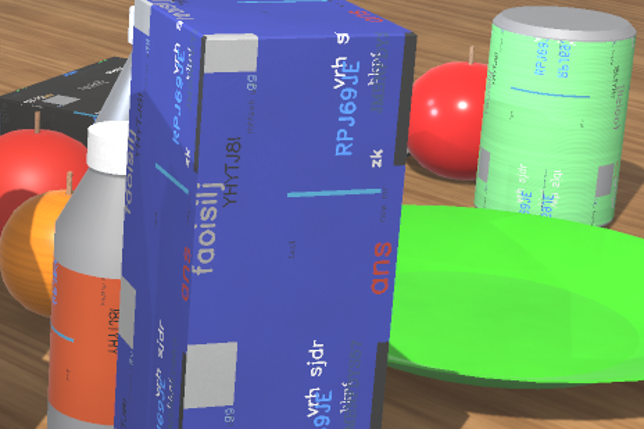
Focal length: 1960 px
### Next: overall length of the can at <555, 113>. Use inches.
About 4.4 inches.

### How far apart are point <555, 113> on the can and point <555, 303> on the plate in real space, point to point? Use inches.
About 5.4 inches.

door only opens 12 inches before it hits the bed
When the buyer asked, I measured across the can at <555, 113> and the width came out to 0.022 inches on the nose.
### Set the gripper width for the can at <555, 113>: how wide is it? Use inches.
Roughly 2.8 inches. The 0.022 inches figure must have the wrong number or unit.

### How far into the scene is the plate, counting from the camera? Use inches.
About 36.2 inches.

